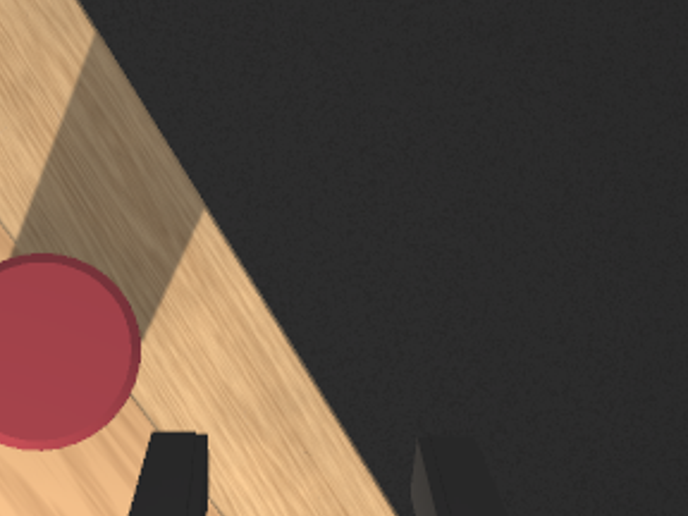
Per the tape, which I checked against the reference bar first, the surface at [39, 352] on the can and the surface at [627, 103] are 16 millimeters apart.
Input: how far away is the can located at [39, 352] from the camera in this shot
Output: ~305 millimeters
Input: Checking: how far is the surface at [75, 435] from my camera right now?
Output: ~306 millimeters
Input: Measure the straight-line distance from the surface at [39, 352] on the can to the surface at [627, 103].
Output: It looks closer to 1489 millimeters, so I'd double-check that 16 millimeters.
